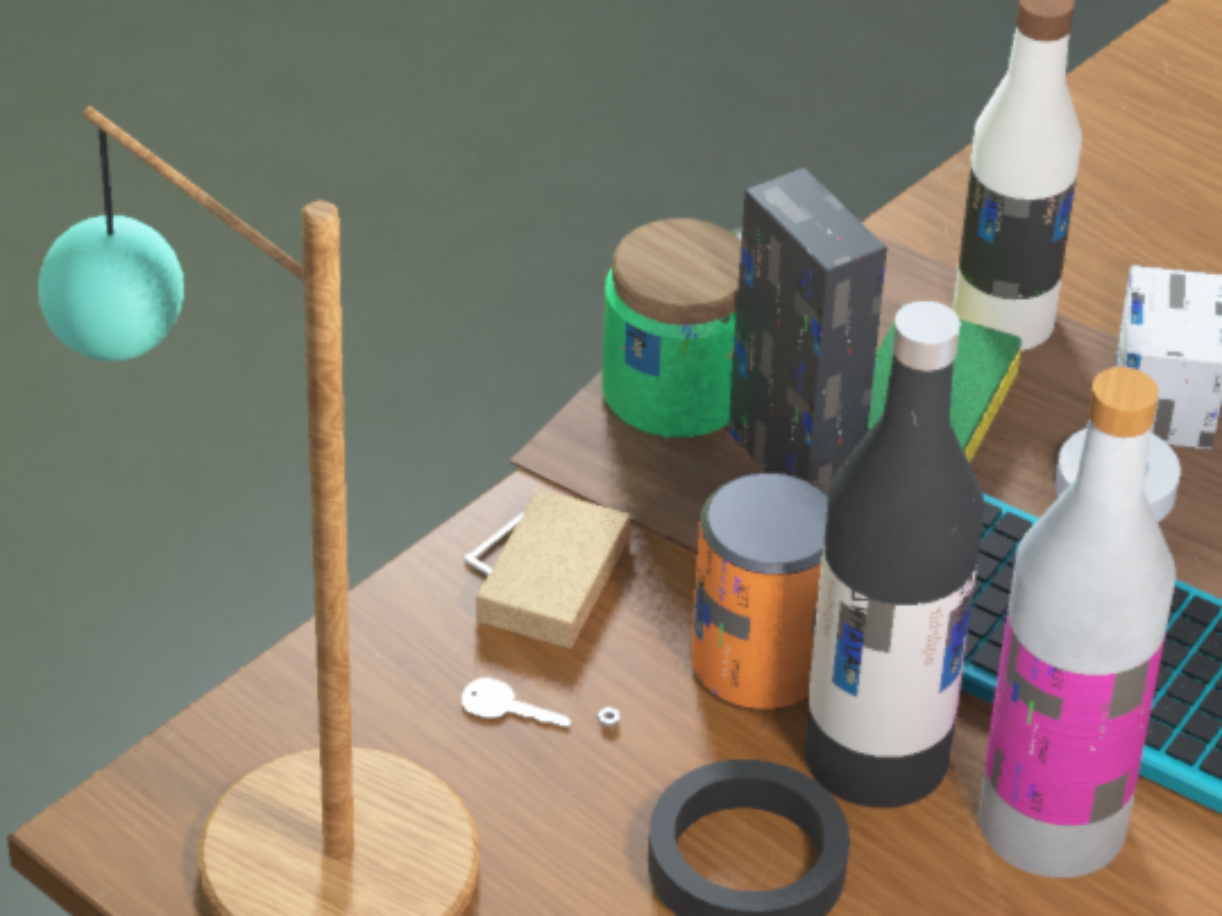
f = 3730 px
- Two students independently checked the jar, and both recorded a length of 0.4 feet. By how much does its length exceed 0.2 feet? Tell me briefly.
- It works out to 0.2 feet.
